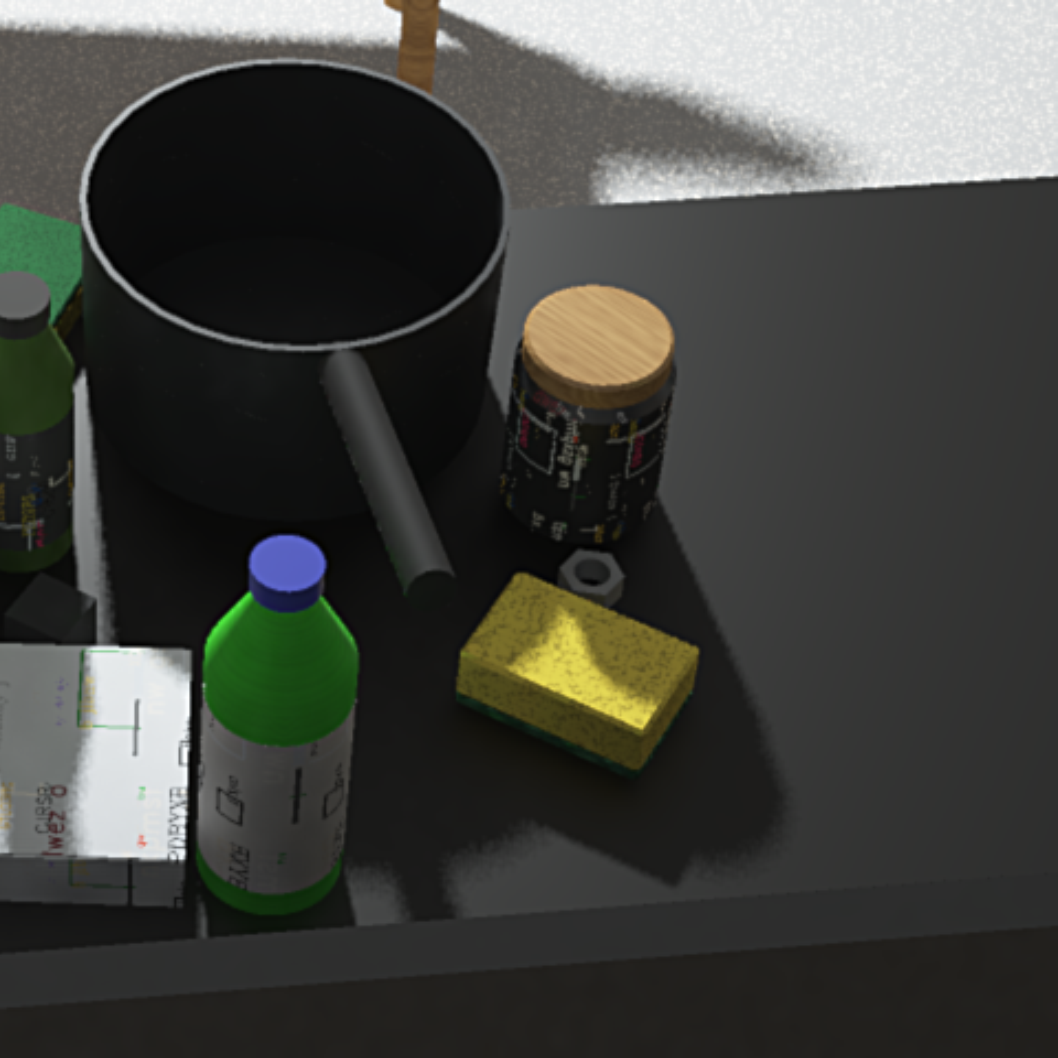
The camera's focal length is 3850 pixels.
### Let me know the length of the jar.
I'd put the jar at 0.4 ft.

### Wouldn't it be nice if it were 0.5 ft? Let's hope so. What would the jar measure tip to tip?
My estimate is 0.4 ft.

